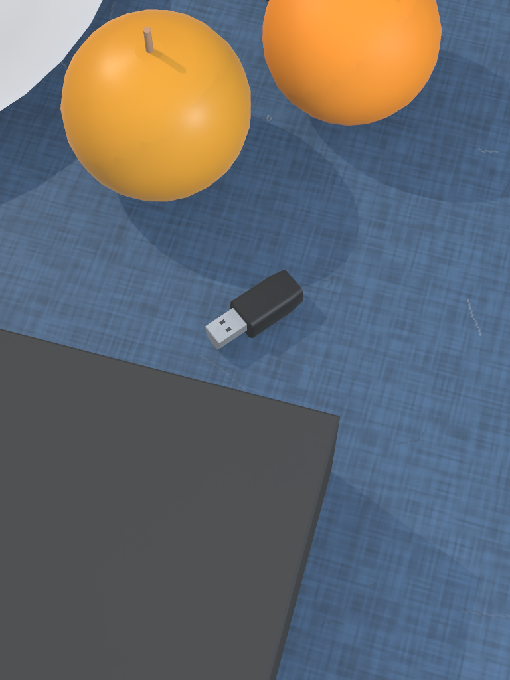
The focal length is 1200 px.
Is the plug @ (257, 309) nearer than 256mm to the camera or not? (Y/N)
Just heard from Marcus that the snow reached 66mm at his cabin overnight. N
